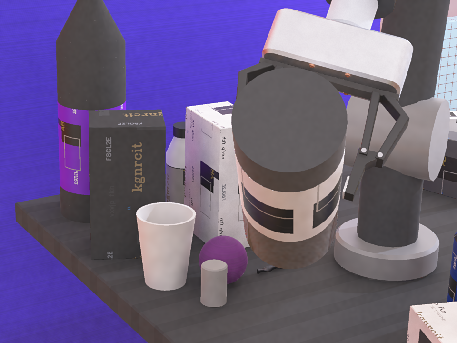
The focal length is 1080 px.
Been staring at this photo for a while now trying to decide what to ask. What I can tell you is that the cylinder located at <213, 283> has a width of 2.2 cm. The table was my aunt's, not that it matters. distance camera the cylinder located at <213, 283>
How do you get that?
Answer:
Real span = 2.2 cm (given)
Endpoints: (201, 283), (226, 284)
Apparent span = √((226 − 201)² + (284 − 283)²) = 25 px
Depth = focal length × real span / apparent span = 1080 × 2.2 / 25 = 95.0 cm
